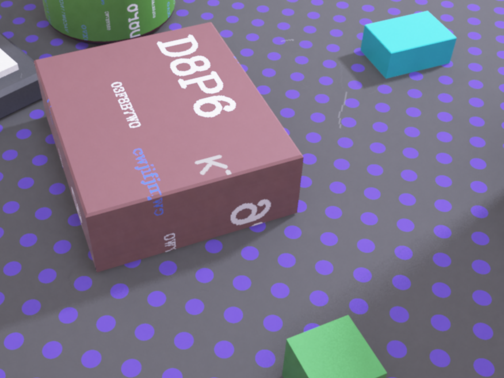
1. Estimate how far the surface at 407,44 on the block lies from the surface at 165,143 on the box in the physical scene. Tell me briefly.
Close to 13.3 centimeters.
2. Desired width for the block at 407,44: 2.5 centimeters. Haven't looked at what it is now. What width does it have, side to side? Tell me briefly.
Around 2.7 centimeters across.
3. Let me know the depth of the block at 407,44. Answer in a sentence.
I'd estimate 31.2 centimeters.
